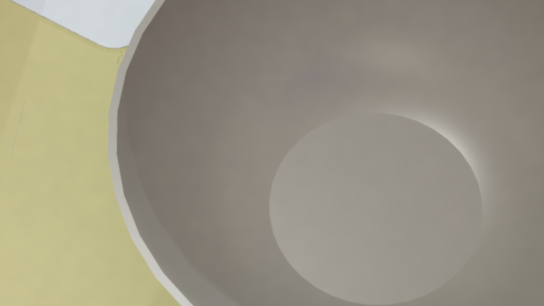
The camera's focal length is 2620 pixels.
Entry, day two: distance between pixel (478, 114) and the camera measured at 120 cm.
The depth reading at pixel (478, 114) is 120 cm.
